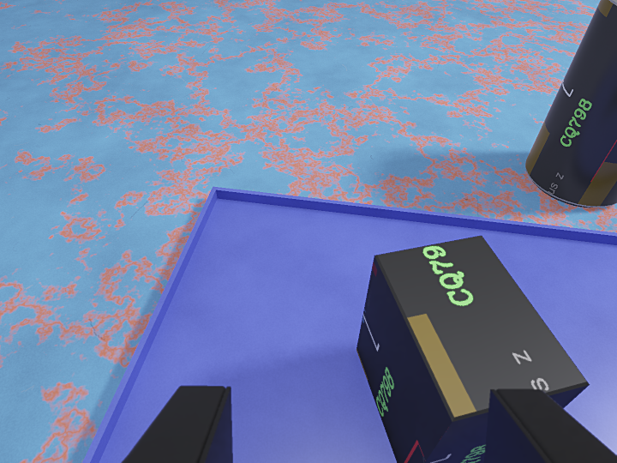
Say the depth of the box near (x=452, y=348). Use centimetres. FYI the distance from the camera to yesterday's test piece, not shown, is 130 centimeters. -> 13.3 centimeters
